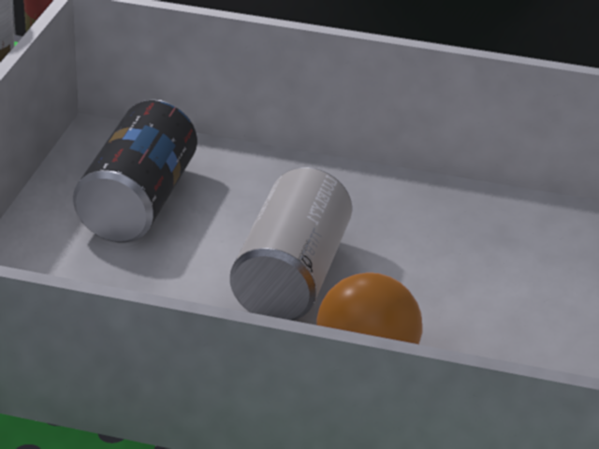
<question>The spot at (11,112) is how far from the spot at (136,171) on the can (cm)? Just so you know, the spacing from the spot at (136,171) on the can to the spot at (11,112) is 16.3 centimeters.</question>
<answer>16.3 centimeters</answer>
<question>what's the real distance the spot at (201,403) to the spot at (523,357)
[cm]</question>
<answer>35.6 centimeters</answer>
